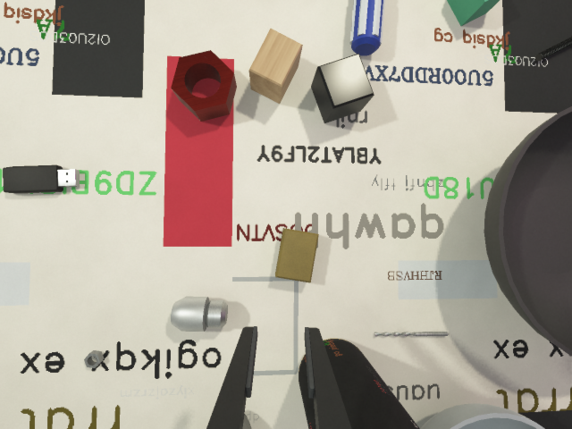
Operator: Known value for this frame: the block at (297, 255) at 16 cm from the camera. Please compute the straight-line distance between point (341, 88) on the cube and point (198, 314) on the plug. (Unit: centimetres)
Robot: 14.3 centimeters
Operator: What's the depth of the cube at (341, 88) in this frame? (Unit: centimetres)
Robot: 15.2 centimeters
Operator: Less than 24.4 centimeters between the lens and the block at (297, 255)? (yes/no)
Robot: yes
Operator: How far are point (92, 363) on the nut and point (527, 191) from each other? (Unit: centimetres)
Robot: 28.2 centimeters
